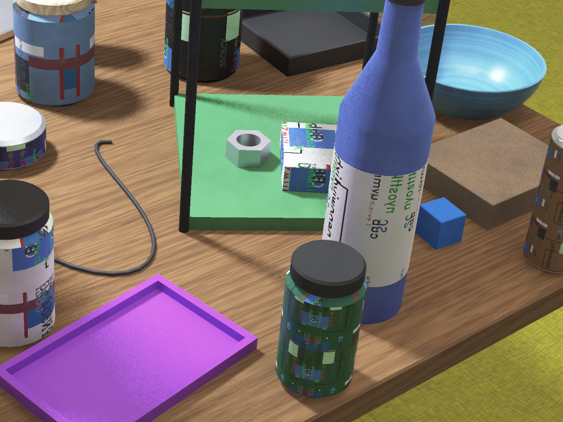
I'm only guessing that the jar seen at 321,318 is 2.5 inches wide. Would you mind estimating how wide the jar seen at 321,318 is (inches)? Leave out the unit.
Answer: 2.4
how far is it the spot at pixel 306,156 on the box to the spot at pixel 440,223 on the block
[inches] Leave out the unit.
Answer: 5.8
